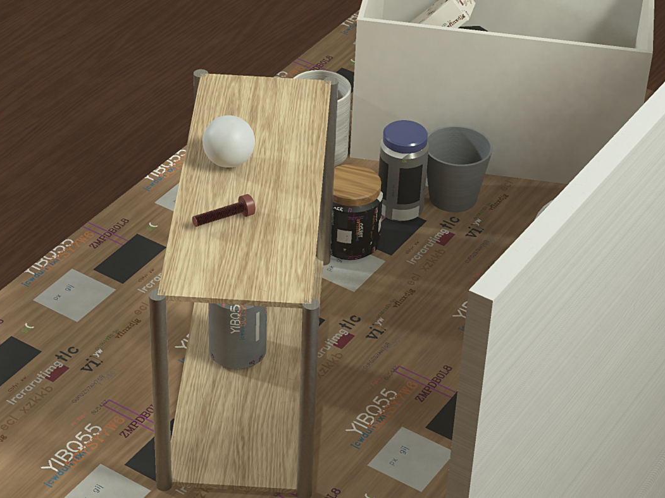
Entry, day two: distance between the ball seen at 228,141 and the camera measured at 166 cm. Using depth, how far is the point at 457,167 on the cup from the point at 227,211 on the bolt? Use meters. 0.45 m
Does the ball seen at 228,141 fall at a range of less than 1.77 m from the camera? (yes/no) yes
